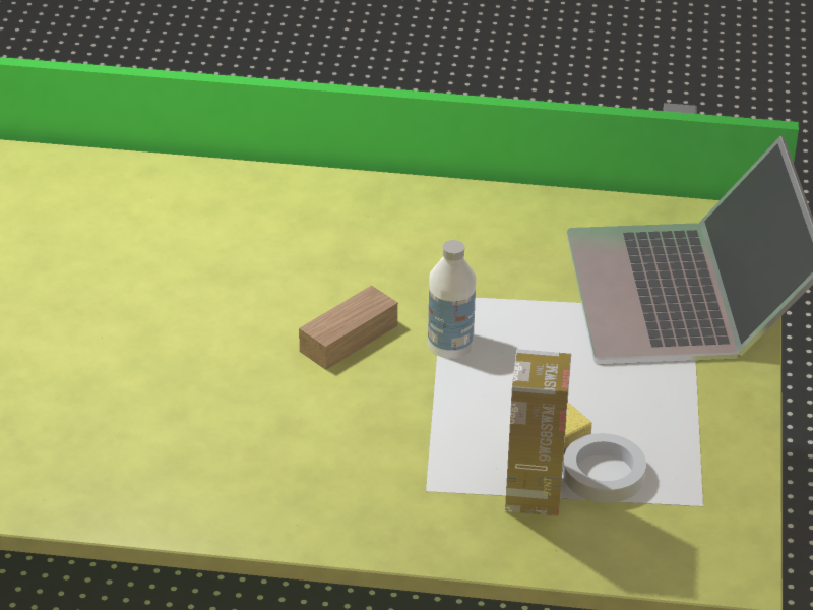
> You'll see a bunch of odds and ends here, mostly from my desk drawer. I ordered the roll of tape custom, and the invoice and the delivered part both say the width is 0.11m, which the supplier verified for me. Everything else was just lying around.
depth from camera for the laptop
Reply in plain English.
The distance from the camera to the laptop is 3.42m.
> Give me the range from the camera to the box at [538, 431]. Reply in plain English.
Measured from the camera, the box at [538, 431] is 2.95m away.
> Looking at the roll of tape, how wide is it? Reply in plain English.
The roll of tape measures 0.11m across.
